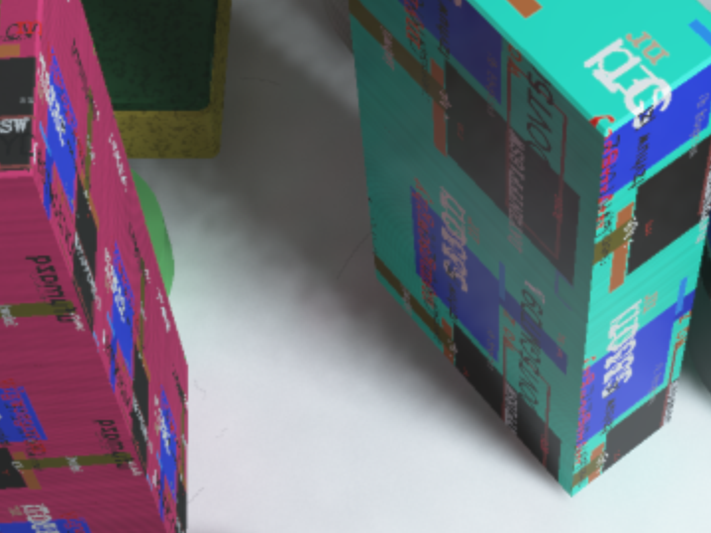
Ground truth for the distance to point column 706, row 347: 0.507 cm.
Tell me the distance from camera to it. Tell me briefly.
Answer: That 0.507 cm doesn't fit this picture. I'd estimate 0.507 m.
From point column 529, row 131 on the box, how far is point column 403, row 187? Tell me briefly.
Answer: Around 0.092 m, point to point.
